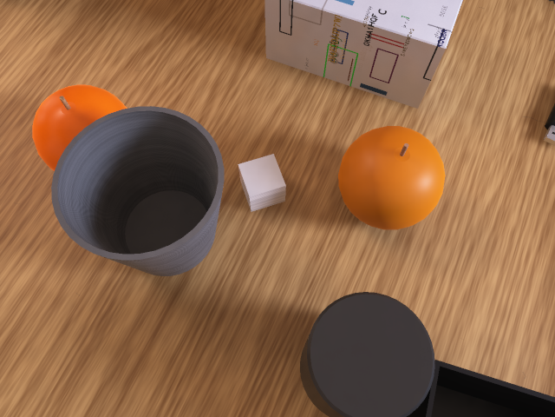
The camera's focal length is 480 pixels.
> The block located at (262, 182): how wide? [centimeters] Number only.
2.6
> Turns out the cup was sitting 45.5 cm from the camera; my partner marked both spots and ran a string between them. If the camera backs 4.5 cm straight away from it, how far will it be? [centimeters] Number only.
50
